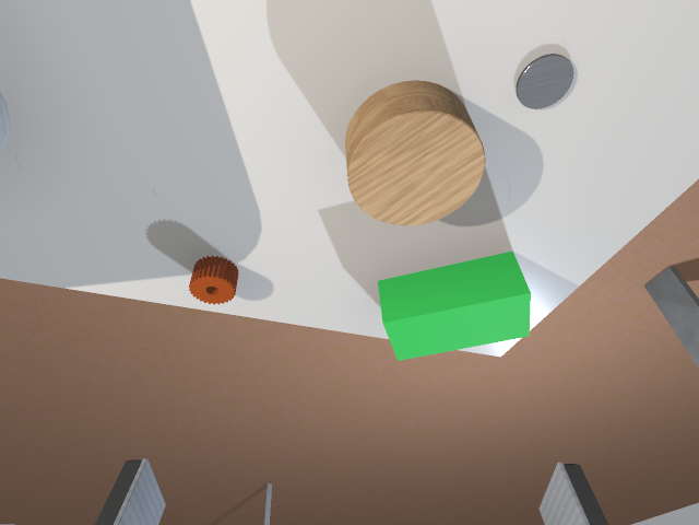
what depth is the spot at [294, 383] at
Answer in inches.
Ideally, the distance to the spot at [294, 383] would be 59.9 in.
79 in.
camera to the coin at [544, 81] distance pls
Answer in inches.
7.1 in.
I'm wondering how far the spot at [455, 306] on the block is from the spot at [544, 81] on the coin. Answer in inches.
4.7 in.
